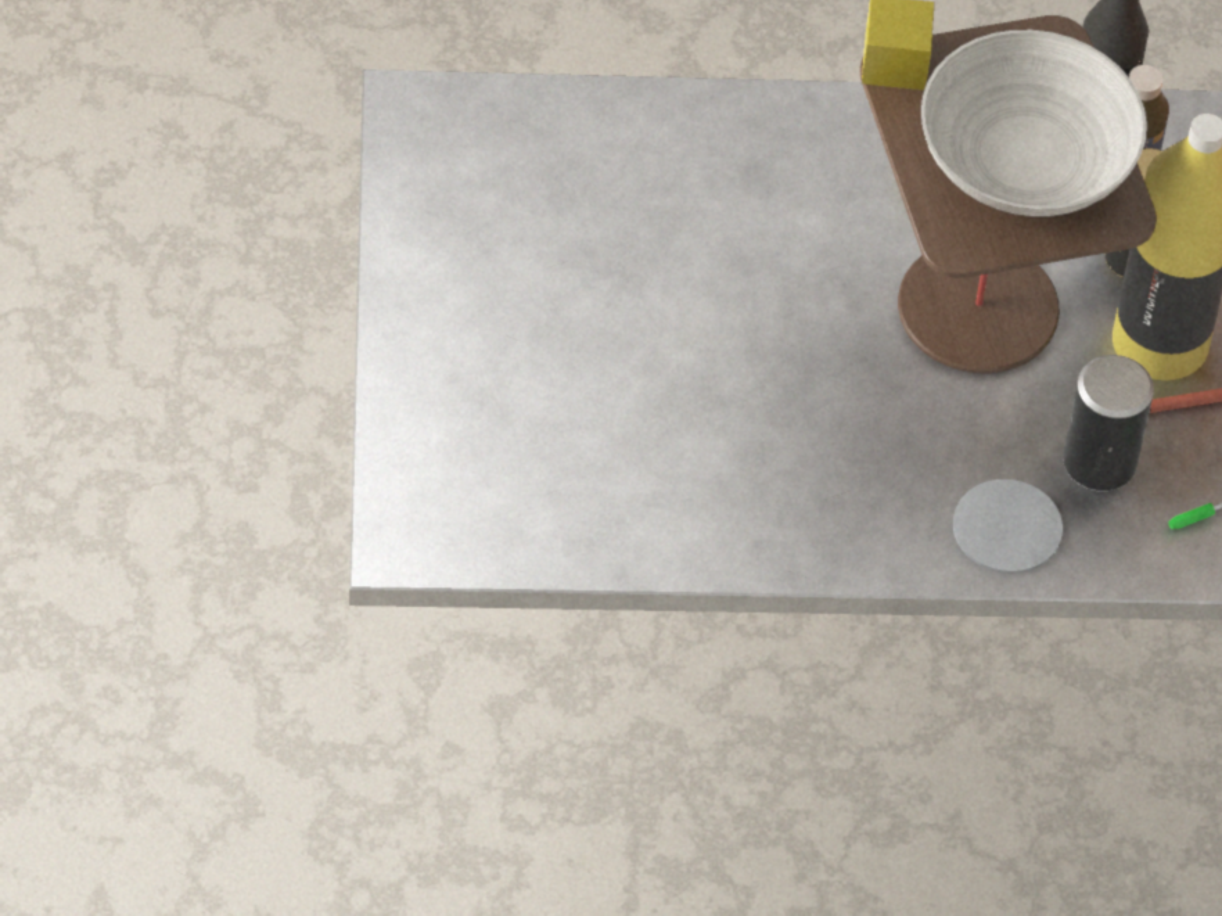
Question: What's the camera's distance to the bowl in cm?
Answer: About 462cm.

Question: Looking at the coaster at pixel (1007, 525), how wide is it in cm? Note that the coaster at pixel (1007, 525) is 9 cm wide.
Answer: 9cm.

